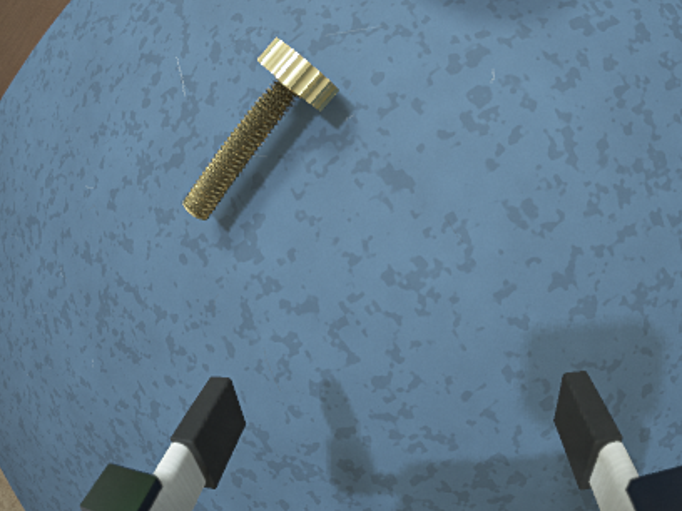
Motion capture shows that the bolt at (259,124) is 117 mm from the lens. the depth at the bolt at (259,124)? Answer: 117 mm
